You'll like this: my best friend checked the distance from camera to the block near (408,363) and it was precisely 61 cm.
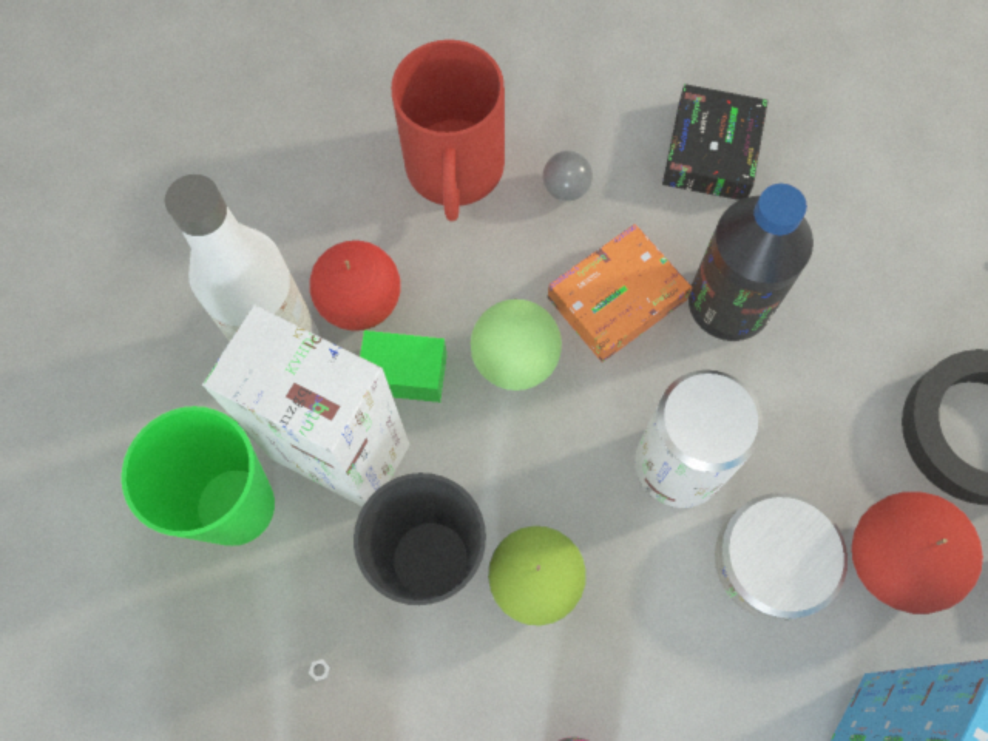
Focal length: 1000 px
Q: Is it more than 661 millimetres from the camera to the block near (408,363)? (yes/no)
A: No
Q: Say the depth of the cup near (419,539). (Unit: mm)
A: 600
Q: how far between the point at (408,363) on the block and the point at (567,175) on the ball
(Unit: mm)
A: 163
